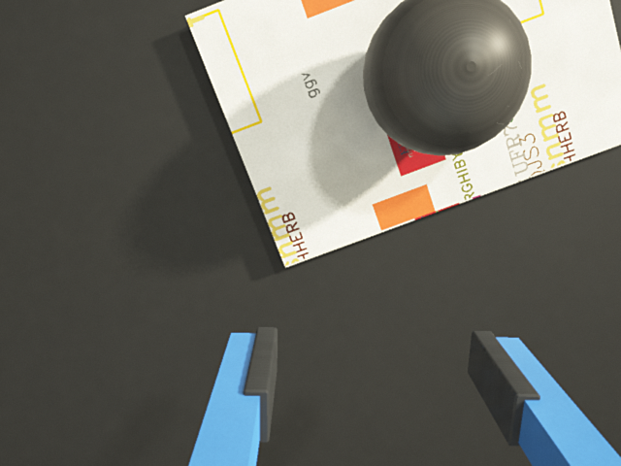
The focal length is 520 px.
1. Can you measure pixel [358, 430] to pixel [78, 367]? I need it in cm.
16 cm
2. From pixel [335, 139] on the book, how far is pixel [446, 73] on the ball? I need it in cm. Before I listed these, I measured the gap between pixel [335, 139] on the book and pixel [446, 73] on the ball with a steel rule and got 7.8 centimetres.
7.8 cm
